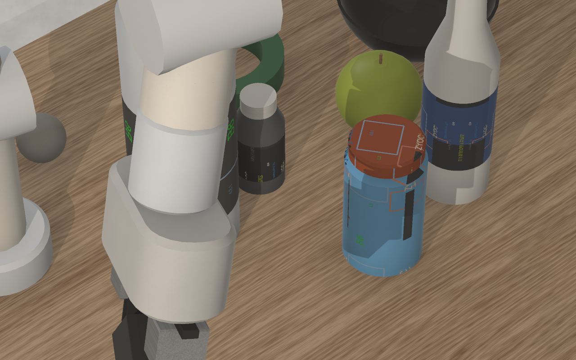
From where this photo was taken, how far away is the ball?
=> It's 1.62 metres away.
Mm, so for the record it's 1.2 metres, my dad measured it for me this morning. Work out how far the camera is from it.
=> That's 1.2 metres.
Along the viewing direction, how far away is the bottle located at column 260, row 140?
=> The depth is 1.17 metres.
